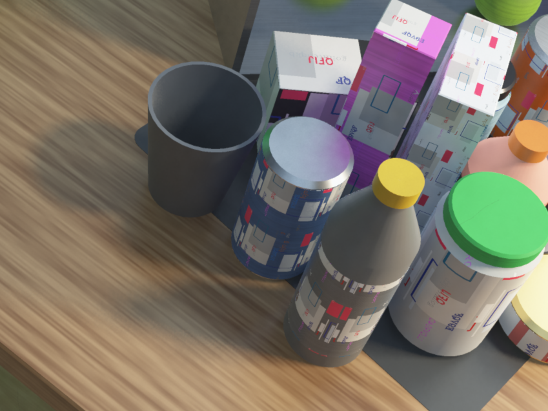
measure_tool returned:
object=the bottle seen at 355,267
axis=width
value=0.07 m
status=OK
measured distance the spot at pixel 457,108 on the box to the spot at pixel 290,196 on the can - 0.15 m.
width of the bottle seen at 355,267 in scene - 0.07 m.
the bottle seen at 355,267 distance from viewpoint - 0.83 m.
